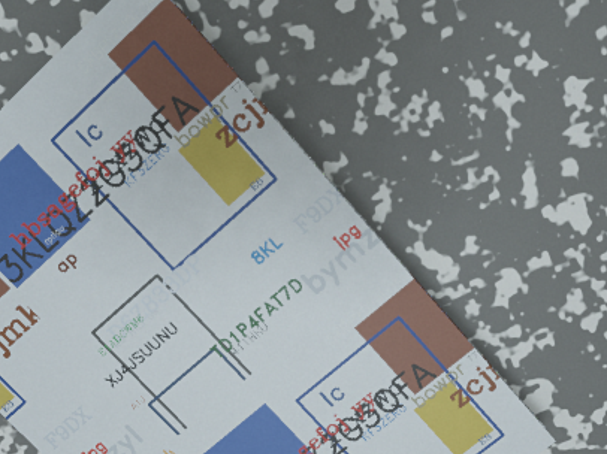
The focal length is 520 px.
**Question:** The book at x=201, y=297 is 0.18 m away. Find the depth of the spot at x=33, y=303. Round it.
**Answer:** The depth is 0.18 m.

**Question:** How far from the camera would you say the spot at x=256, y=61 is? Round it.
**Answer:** The camera is 0.18 m from the spot at x=256, y=61.

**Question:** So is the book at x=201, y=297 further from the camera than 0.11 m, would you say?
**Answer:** Yes.

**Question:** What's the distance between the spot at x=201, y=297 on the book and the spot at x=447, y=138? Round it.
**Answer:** Straight line: 0.1 m.

